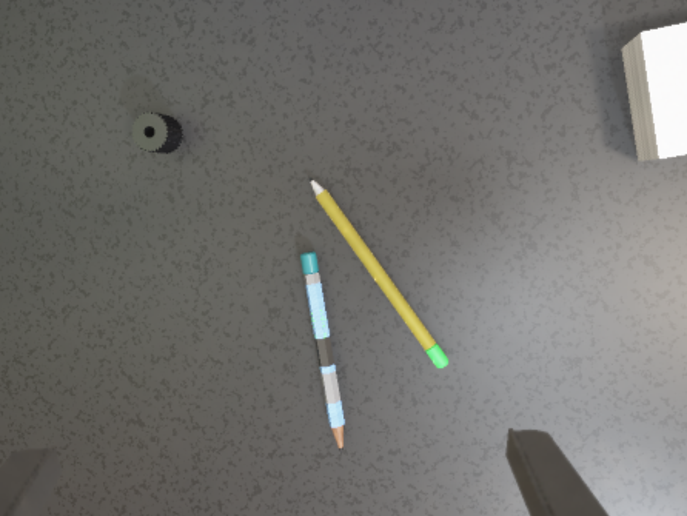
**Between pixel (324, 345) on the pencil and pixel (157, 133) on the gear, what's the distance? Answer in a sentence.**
Going straight from pixel (324, 345) on the pencil to pixel (157, 133) on the gear covers 16.1 cm.

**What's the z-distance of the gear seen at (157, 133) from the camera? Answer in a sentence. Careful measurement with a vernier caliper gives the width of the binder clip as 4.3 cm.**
Along the camera's viewing axis, the gear seen at (157, 133) is 33.6 cm out.

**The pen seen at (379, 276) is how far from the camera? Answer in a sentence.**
Along the camera's viewing axis, the pen seen at (379, 276) is 33.2 cm out.

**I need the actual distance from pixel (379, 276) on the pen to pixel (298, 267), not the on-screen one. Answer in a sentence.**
Between pixel (379, 276) on the pen and pixel (298, 267), the distance is 5.2 cm.

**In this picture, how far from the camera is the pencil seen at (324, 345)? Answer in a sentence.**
The pencil seen at (324, 345) has a depth from the camera of 34.3 cm.

